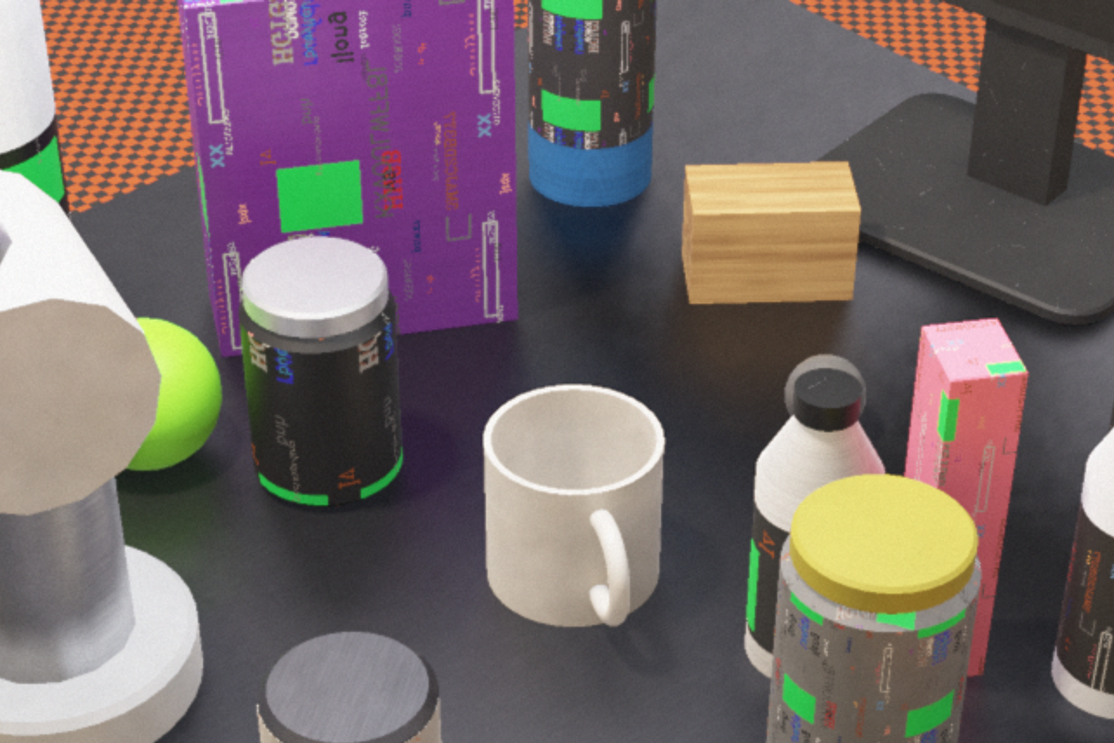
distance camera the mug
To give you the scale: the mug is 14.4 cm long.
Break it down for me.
Actual span ≈ 14.4 cm, as given
Opposite edges: (573, 386), (573, 625)
Span in pixels = 625 − 386 = 239 px
Focal length ≈ 2440 px
Depth = focal length × actual span ÷ span in pixels = 2440 × 14.4 ÷ 239 = 147.0 cm
